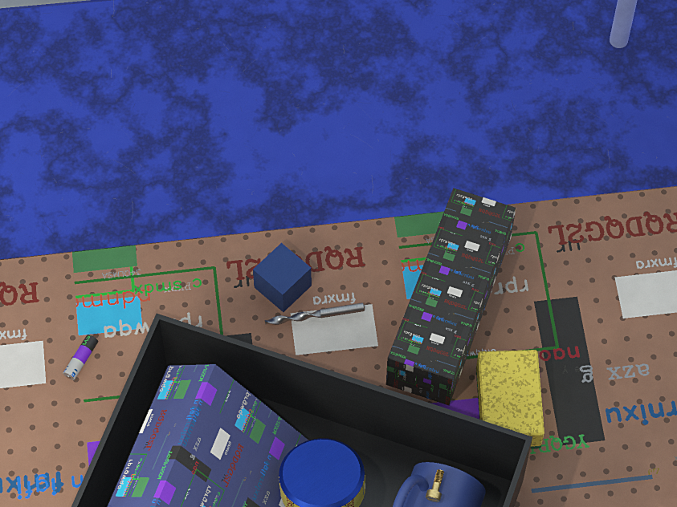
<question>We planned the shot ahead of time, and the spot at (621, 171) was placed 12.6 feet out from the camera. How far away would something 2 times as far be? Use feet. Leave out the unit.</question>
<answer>25.2</answer>
